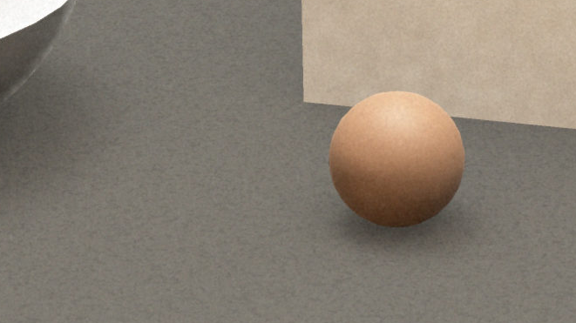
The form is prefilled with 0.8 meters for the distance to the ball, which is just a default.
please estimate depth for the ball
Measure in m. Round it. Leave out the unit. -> 0.66
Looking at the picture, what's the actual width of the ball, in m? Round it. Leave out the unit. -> 0.04
